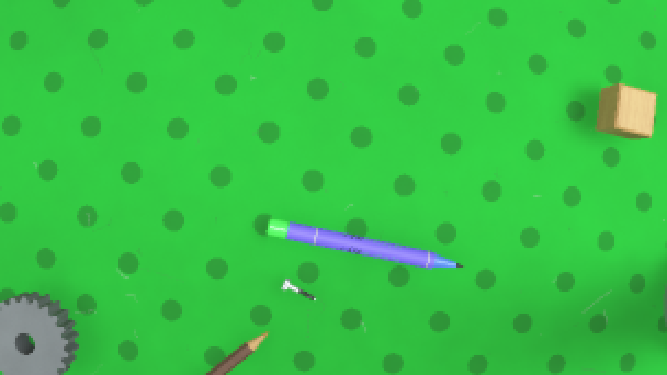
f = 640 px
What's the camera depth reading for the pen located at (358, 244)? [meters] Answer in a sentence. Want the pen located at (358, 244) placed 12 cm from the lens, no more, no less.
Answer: In camera coordinates, the pen located at (358, 244) has a depth of 0.376 m.
